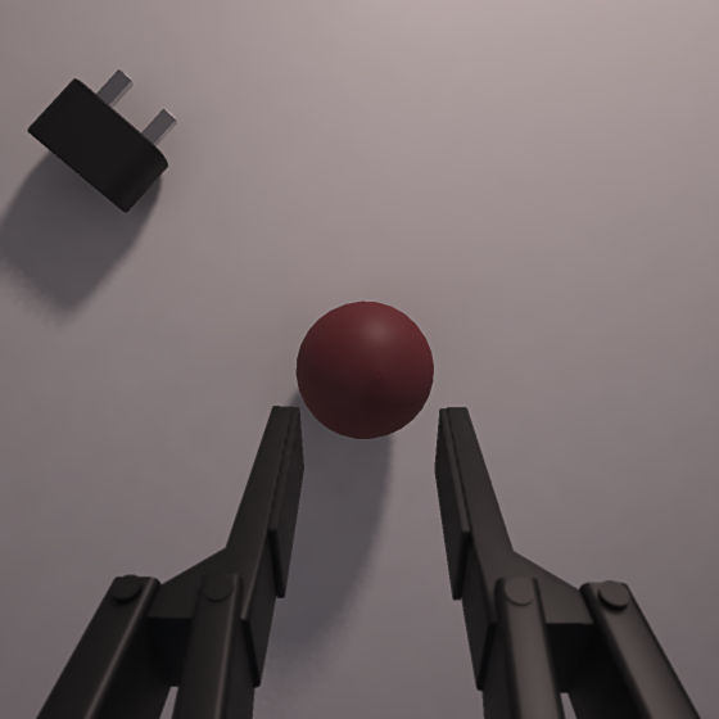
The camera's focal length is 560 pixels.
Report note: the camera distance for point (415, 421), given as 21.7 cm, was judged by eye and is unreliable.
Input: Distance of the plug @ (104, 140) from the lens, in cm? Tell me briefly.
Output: Approximately 21.2 cm.
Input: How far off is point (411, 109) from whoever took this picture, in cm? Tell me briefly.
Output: Around 25.8 cm.
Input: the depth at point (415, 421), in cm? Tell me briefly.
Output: Roughly 26.5 cm from the viewpoint.
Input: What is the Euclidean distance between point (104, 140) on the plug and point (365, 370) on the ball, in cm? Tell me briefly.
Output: Roughly 13.3 cm.
